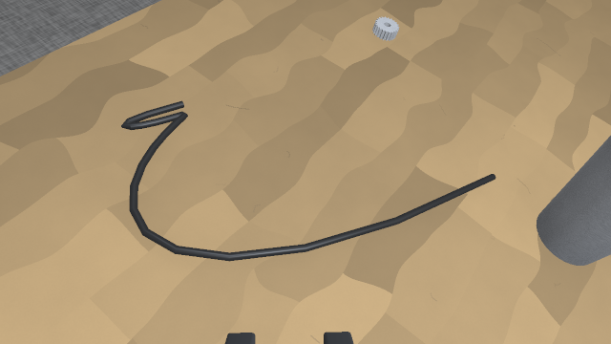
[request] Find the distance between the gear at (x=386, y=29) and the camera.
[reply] Maybe 413 mm.
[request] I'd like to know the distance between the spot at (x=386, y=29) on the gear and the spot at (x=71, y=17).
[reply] I get 1150 mm.
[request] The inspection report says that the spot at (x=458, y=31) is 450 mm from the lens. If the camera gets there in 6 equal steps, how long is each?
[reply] That would be 75 mm.
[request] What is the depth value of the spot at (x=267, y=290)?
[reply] The depth is 259 mm.
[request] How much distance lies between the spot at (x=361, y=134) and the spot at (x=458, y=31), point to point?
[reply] It comes to 188 mm.
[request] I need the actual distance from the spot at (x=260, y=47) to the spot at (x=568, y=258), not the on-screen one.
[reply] I get 278 mm.
